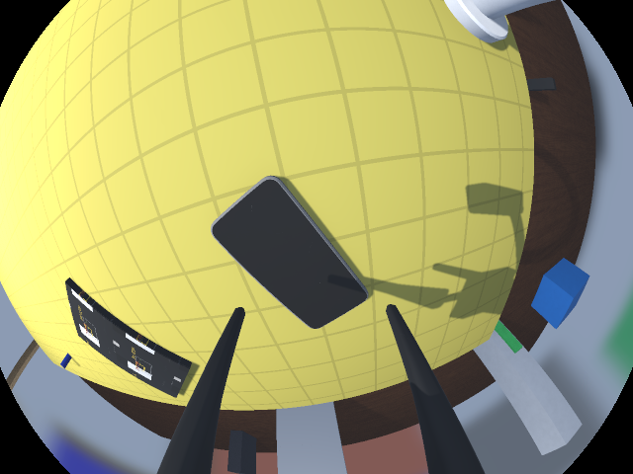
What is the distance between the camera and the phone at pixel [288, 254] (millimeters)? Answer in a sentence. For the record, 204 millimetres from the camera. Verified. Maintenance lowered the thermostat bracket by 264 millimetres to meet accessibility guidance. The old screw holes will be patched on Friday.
No need to estimate: it's 204 mm.
